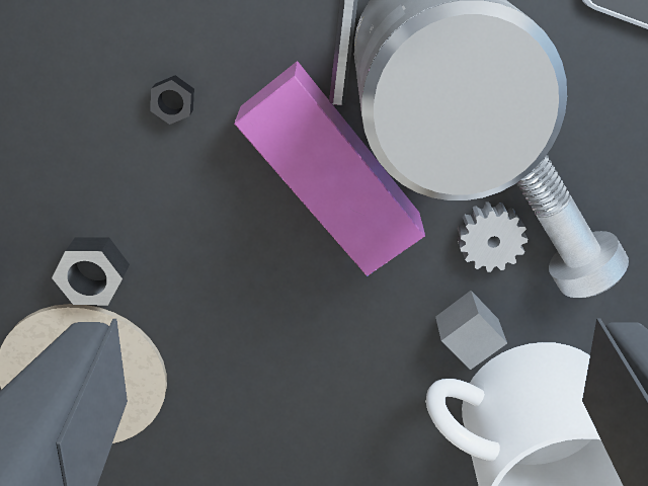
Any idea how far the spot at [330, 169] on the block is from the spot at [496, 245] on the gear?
10.2 centimetres
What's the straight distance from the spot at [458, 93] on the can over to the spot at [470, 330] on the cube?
17.5 centimetres
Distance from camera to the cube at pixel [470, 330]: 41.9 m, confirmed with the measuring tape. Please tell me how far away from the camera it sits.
Roughly 41.9 centimetres. The 41.9 m figure must have the wrong number or unit.
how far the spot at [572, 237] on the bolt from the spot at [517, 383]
8.8 centimetres
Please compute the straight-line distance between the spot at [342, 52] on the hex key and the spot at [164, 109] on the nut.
9.2 centimetres
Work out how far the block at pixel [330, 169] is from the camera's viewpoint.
37.4 centimetres
